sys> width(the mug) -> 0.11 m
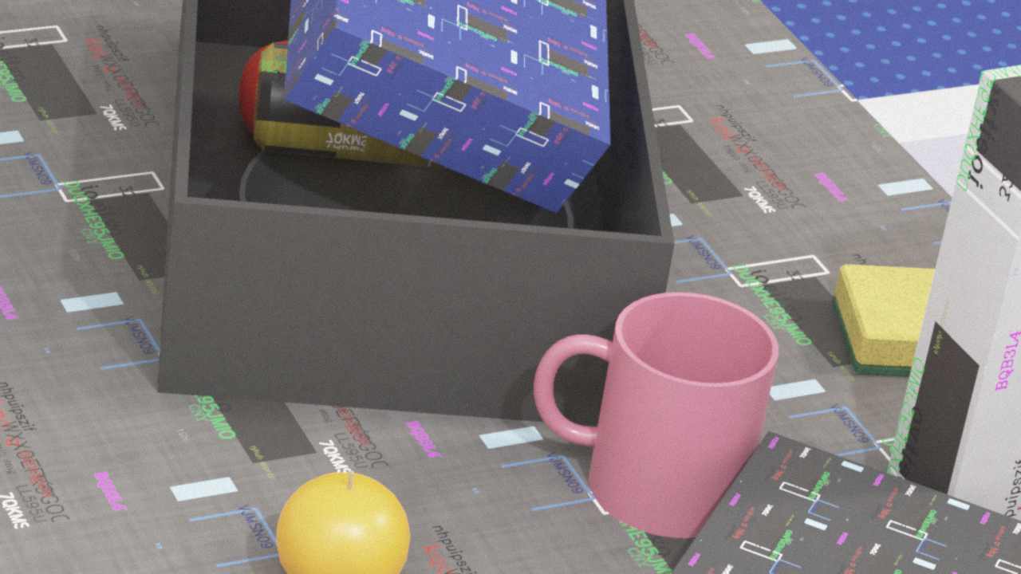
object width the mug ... 0.11 m
